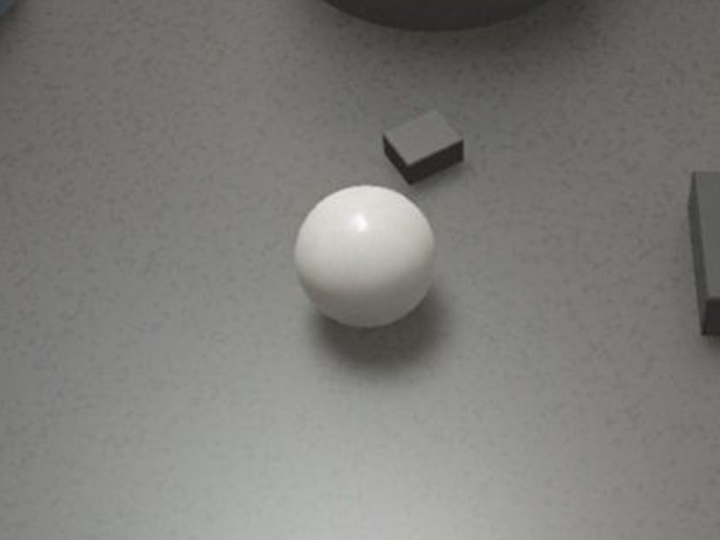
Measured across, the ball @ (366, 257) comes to 0.06m.
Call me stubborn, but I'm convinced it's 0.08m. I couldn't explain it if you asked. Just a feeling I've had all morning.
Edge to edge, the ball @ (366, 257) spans 0.06m.
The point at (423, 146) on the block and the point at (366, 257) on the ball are 0.12m apart.
